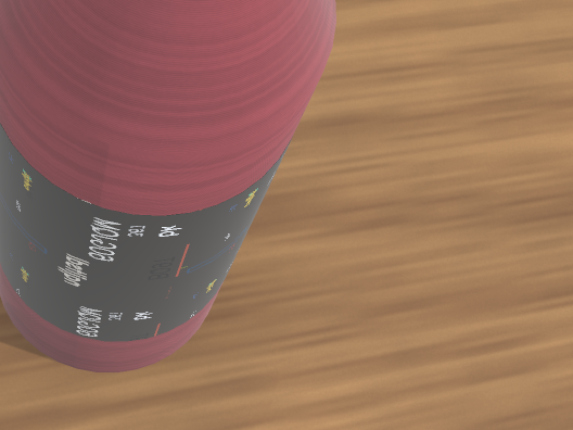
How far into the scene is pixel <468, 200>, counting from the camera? About 484 mm.
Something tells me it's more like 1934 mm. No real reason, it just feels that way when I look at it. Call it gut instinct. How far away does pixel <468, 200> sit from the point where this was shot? About 484 mm.
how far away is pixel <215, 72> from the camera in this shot About 251 mm.
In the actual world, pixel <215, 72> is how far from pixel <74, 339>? About 173 mm.
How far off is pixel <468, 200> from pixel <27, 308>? About 176 mm.
